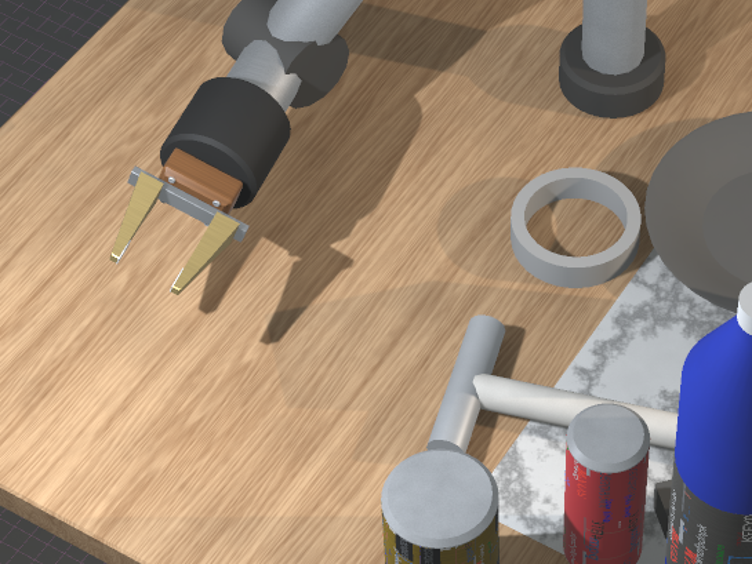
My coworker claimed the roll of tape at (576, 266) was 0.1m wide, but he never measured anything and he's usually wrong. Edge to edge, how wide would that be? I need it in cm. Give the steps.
Depth: about 184.1 cm
Opposite edges: (511, 227), (639, 227)
Apparent size = 639 - 511 = 128 px
Focal length: about 2510 px
True size = depth * apparent size / focal length = 184.1 * 128 / 2510 = 9.4 cm
